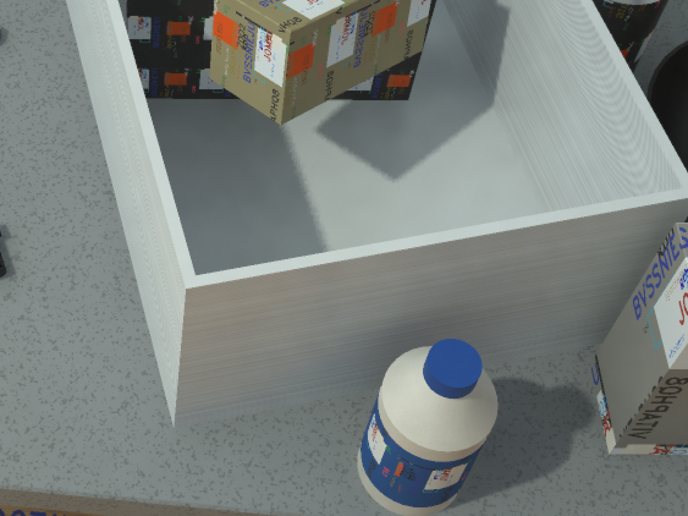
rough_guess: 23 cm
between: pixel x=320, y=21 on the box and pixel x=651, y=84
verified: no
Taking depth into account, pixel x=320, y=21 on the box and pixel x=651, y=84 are 30 cm apart.
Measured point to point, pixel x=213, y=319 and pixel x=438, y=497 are 18 cm apart.
